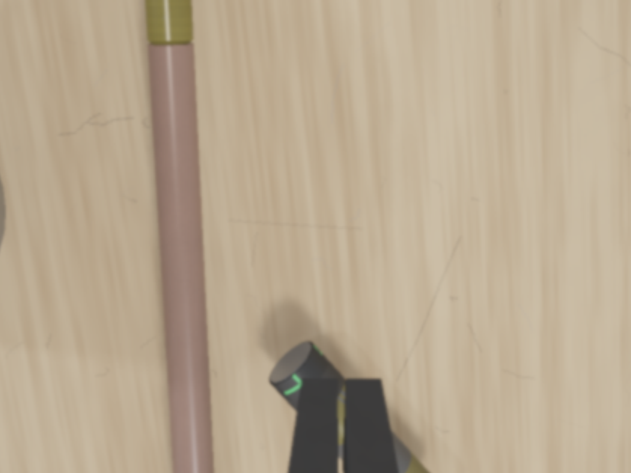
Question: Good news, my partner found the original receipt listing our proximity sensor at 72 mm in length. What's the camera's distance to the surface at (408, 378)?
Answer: Around 214 mm

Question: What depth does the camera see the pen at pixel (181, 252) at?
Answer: Around 189 mm

